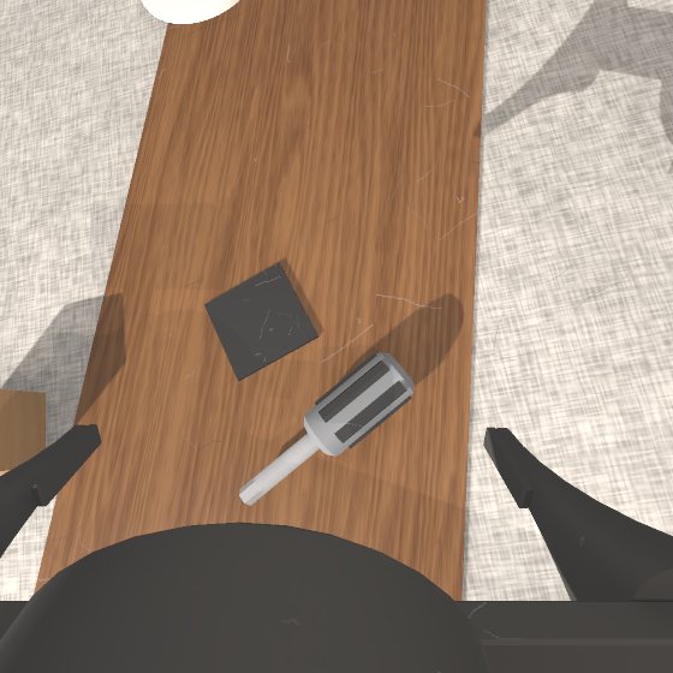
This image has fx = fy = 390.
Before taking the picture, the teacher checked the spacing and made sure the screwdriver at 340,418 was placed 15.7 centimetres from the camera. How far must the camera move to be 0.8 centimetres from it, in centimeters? 14.9
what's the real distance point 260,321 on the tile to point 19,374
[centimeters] 14.2
